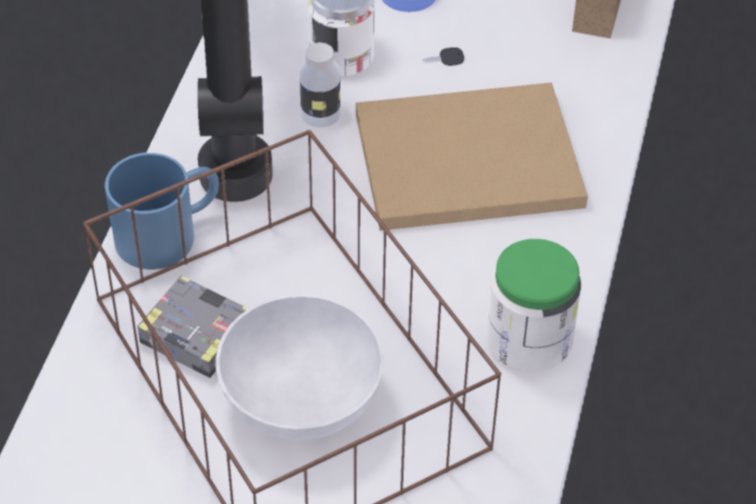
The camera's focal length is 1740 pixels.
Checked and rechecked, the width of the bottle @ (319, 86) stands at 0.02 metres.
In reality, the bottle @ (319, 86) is 0.02 metres wide.
